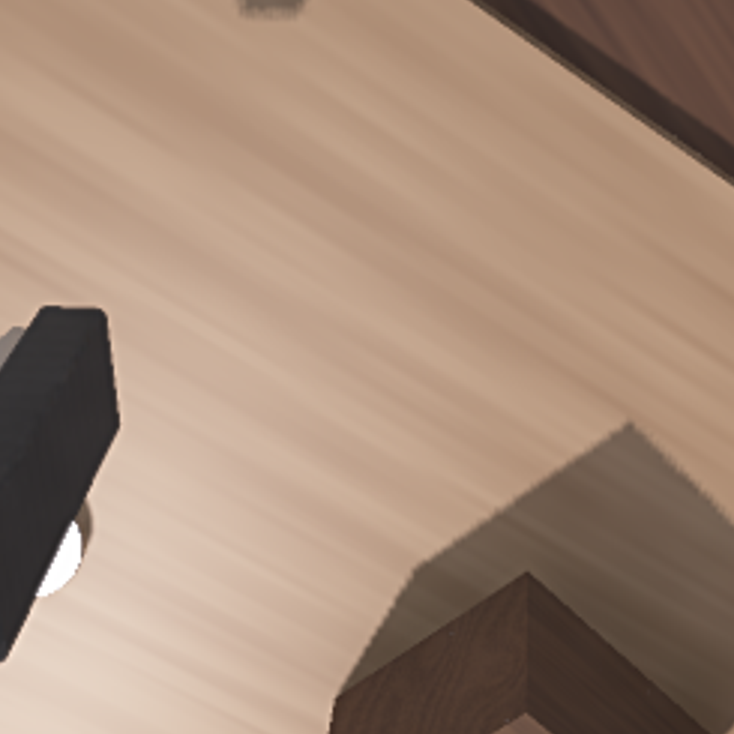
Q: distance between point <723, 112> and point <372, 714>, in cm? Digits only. 8.3
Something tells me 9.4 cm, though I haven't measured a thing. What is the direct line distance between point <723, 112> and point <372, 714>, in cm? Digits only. 8.3
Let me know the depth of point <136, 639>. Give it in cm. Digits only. 17.3
